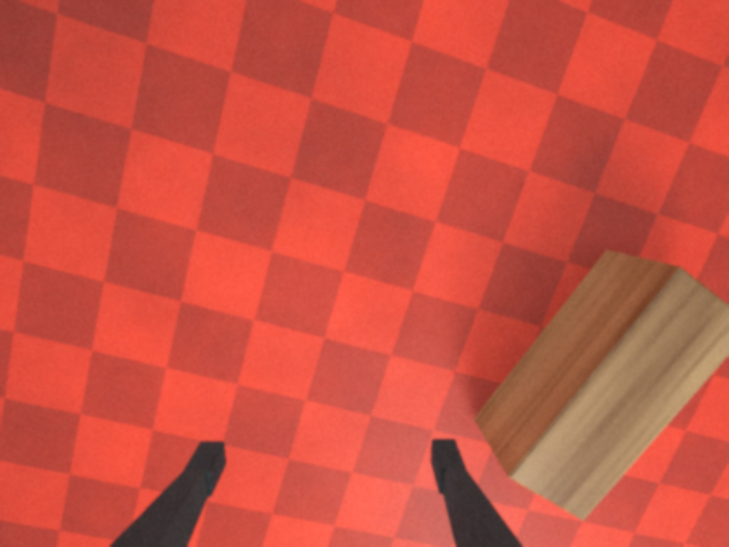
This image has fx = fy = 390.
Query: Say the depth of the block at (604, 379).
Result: around 135mm
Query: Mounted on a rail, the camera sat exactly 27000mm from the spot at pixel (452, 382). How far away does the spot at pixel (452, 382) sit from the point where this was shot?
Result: 27000mm can't be right. It looks like about 173mm.
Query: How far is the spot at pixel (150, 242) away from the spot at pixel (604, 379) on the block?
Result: around 173mm
